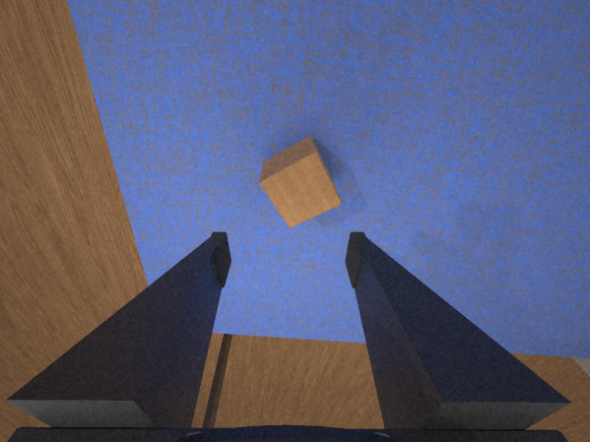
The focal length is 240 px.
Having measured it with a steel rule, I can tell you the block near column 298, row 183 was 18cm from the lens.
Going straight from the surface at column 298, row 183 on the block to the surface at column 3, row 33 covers 127cm.
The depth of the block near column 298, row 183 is 18cm.
